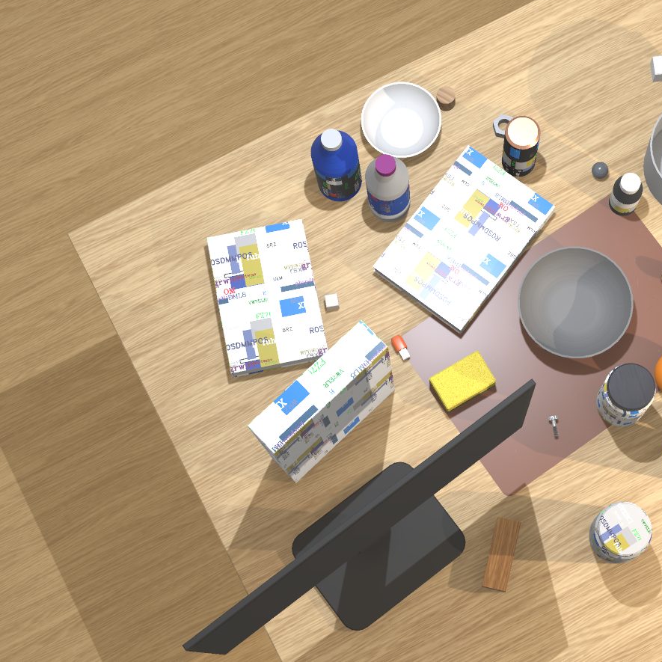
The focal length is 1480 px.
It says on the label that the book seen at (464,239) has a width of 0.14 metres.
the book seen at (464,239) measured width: 0.14 metres
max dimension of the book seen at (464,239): 0.21 metres
